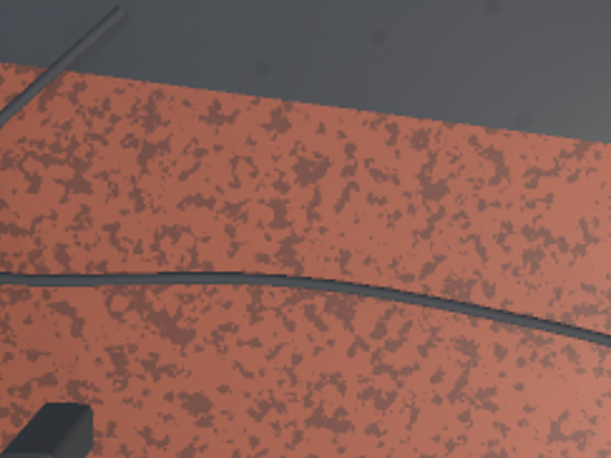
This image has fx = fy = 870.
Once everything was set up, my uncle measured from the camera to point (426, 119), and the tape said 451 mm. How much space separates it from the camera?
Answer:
451 mm.
